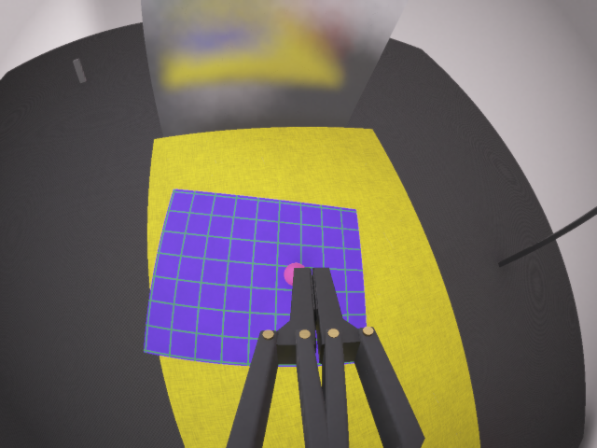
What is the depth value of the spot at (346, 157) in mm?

approx. 598 millimetres

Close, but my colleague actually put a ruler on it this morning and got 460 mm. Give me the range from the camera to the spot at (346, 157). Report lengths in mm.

460 millimetres

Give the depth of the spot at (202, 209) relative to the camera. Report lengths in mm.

approx. 345 millimetres

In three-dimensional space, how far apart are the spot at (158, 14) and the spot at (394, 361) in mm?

approx. 657 millimetres

